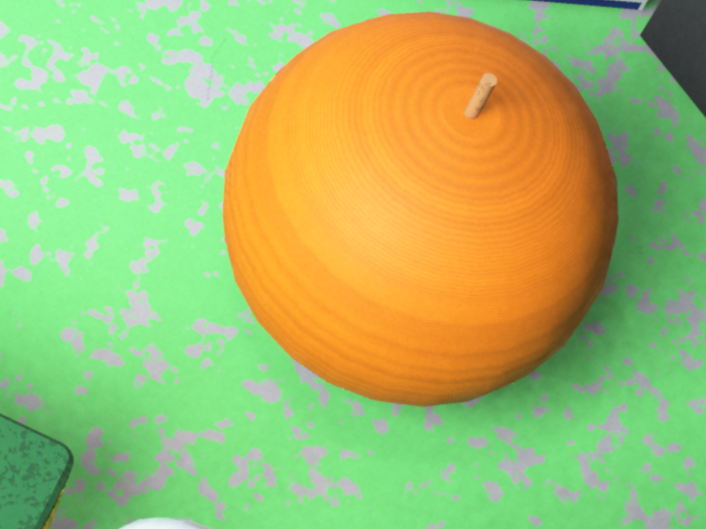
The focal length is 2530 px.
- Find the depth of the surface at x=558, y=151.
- I'd say 421 mm.
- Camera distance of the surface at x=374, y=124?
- Estimated at 415 mm.
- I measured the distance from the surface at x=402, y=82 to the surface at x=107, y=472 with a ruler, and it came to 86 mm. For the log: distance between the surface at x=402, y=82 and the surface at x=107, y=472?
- You said it's 86 mm.
